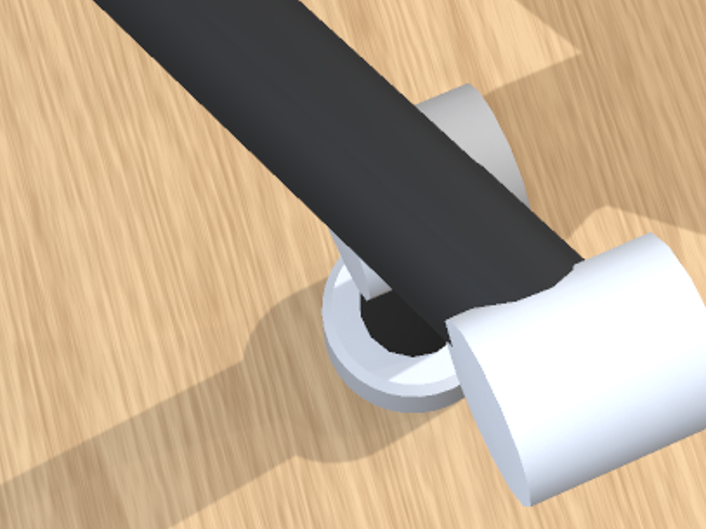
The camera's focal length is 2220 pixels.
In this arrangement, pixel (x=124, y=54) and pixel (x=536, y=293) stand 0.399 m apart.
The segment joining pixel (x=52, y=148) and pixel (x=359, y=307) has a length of 0.155 m.
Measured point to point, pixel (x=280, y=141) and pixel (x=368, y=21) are 0.336 m apart.
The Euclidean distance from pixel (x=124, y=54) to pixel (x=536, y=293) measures 0.399 m.
